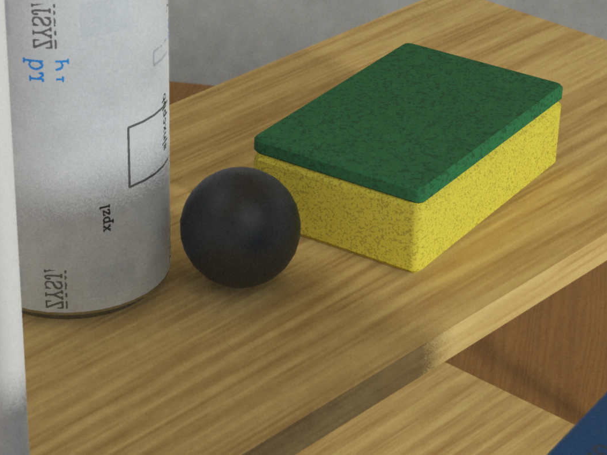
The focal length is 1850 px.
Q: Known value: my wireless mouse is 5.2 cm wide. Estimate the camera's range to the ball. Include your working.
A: Physical span ≈ 3.9 cm
Endpoints: (197, 184), (282, 269)
Span in the image = sqrt((282 - 197)^2 + (269 - 184)^2) = 120 px
Depth = focal length * physical span / span in the image = 1850 * 3.9 / 120 = 60.1 cm
